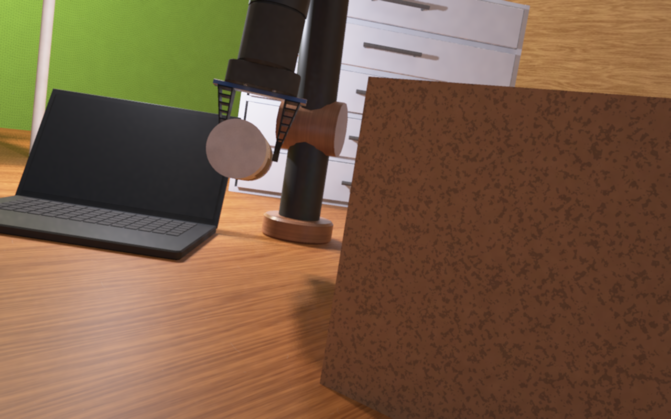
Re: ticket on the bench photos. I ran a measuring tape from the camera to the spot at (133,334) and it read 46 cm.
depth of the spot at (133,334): 46 cm
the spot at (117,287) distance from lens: 57 cm
